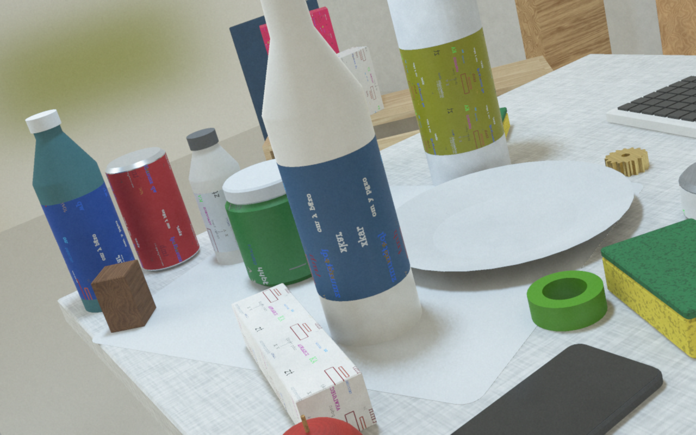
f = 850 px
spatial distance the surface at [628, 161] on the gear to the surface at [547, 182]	0.078 metres
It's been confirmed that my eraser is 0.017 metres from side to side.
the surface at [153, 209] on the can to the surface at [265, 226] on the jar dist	0.177 metres
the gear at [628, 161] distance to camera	0.81 metres
